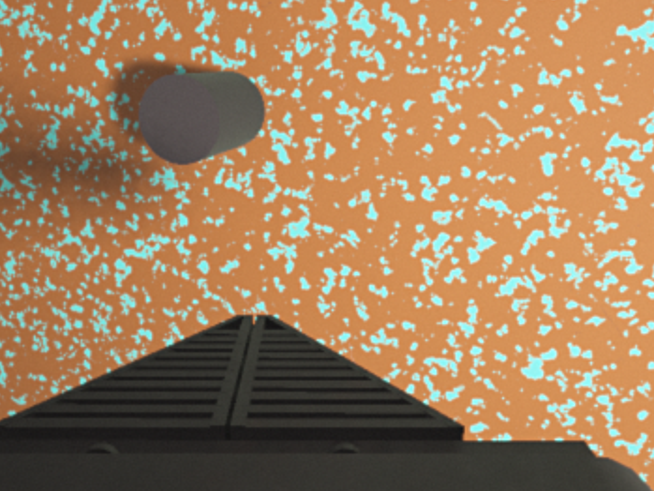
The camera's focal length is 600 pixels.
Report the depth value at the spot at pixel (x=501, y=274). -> 32.2 centimetres.
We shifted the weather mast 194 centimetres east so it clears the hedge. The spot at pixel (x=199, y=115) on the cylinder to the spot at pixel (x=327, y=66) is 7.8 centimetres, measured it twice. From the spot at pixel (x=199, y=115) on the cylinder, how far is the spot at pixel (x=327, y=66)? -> 7.8 centimetres.
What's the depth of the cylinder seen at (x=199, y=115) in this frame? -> 27.5 centimetres.
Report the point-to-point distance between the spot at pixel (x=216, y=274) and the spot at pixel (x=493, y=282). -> 16.2 centimetres.
